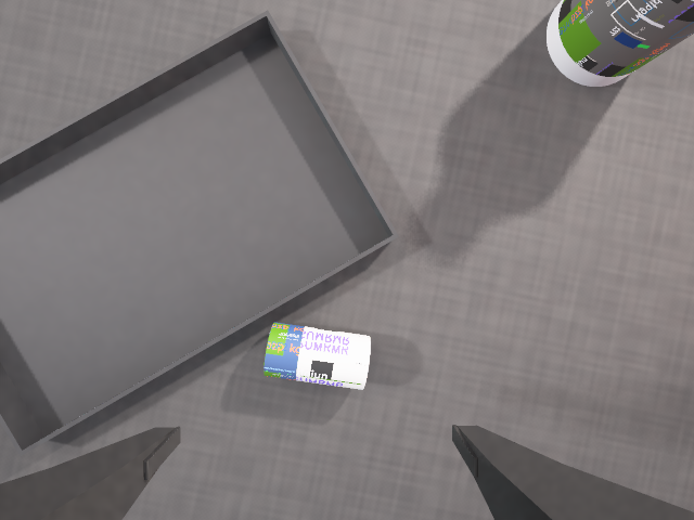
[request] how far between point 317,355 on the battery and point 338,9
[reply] The segment joining point 317,355 on the battery and point 338,9 has a length of 22.7 cm.
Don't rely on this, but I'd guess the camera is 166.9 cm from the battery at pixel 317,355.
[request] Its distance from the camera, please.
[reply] The z-distance from the camera to the battery at pixel 317,355 is 23.6 cm.
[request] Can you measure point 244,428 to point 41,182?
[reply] A straight line from point 244,428 to point 41,182 would be 20.7 cm long.
